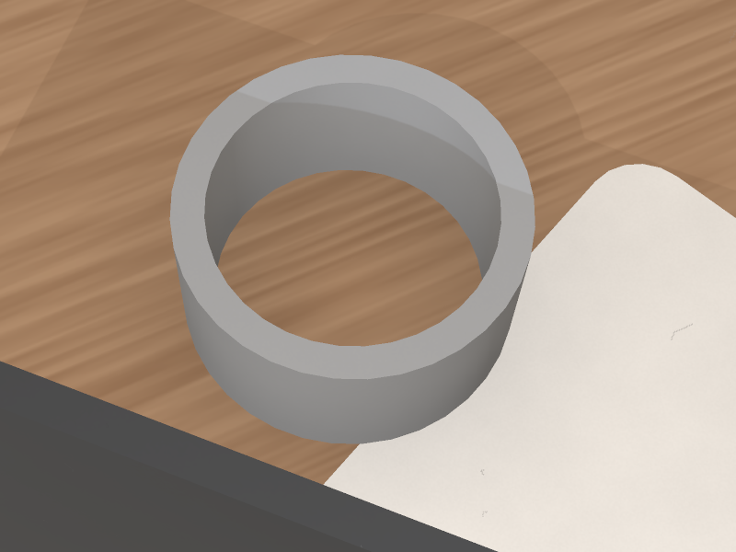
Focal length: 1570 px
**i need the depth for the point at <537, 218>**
About 45.8 cm.

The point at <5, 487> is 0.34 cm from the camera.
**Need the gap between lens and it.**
0.34 cm can't be right. It looks like about 29.6 cm.

